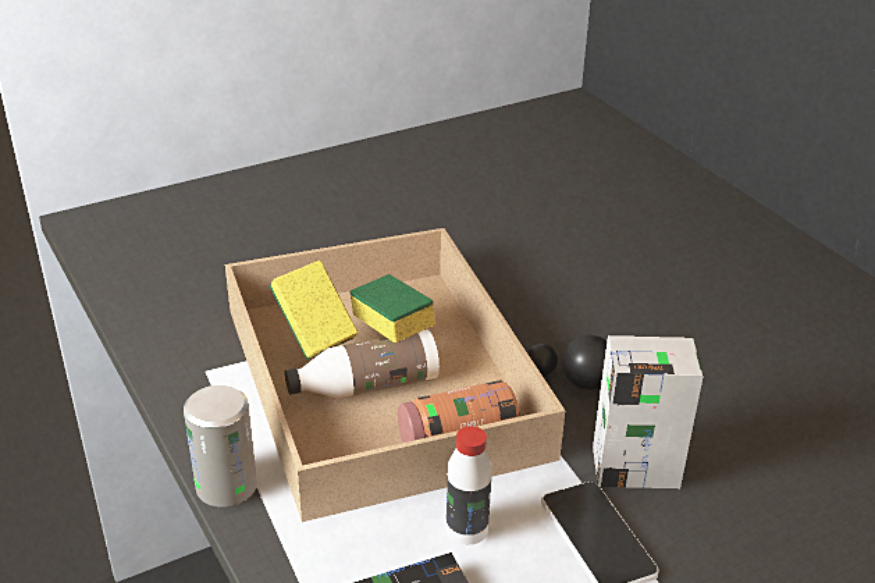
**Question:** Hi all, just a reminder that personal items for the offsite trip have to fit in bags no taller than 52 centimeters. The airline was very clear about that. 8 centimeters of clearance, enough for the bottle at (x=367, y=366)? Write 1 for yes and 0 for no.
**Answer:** 1

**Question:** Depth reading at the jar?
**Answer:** Looks like 124 centimeters.

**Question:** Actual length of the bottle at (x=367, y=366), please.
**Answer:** Maybe 18 centimeters.

